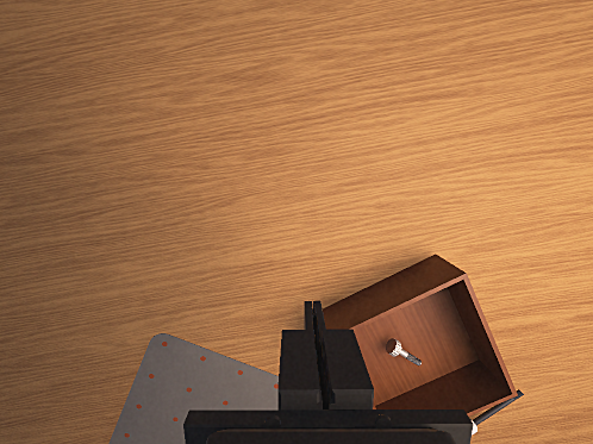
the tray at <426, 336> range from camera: 260 mm.
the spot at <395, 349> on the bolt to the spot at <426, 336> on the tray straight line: 37 mm.
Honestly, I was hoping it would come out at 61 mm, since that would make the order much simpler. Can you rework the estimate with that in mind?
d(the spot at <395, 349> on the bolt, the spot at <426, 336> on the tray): 37 mm.
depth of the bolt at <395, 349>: 247 mm.
